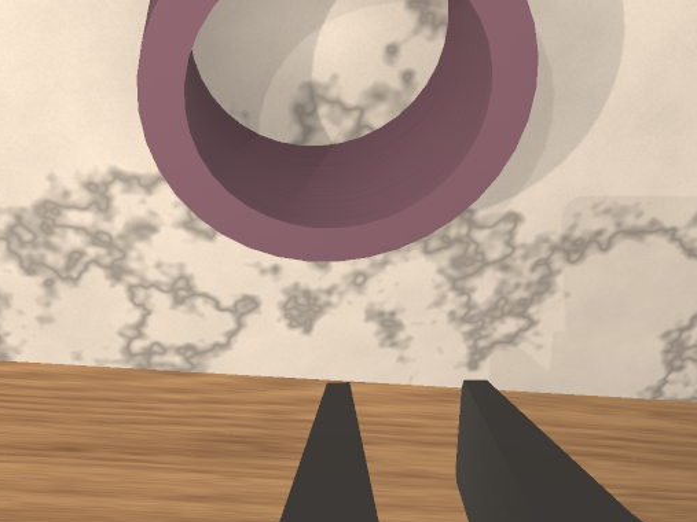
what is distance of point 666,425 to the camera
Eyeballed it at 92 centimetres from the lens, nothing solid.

36.8 centimetres

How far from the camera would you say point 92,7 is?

23.1 centimetres

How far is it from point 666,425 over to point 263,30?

24.7 centimetres

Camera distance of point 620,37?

25.9 centimetres

